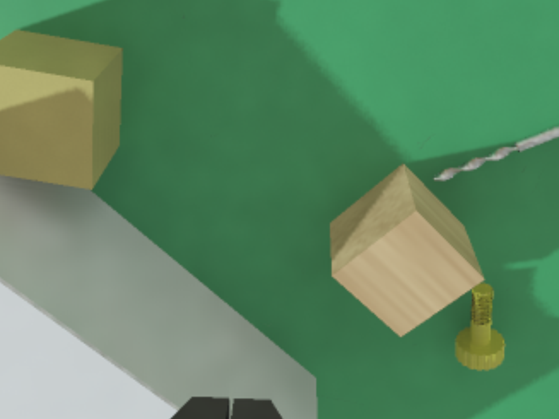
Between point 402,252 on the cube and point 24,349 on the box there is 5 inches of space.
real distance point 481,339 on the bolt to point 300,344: 3 inches
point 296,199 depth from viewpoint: 10 inches
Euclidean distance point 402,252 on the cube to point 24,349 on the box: 5 inches
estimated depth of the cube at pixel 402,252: 9 inches
